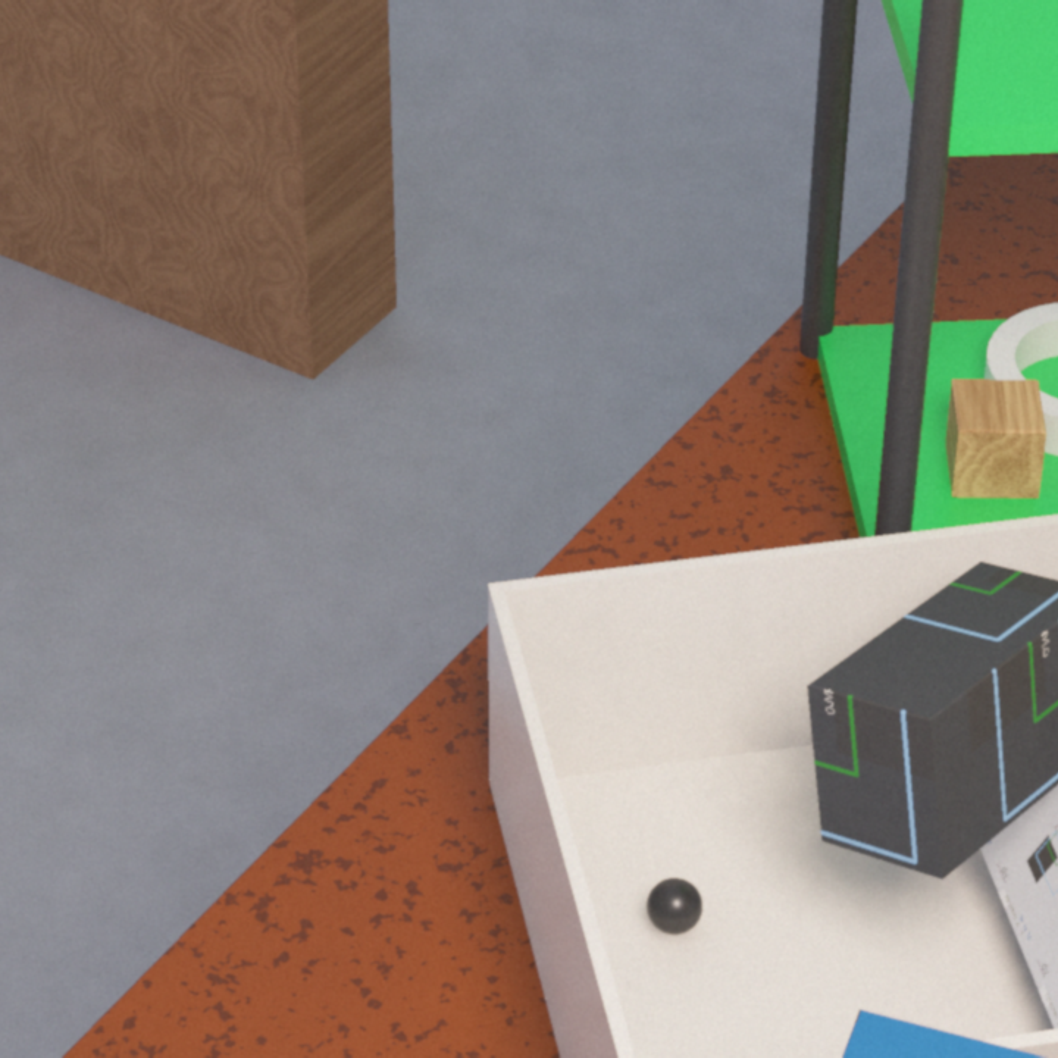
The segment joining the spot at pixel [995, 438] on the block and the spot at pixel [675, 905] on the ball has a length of 0.34 metres.
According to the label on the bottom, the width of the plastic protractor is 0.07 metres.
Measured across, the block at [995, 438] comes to 0.05 metres.
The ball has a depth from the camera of 1.43 metres.
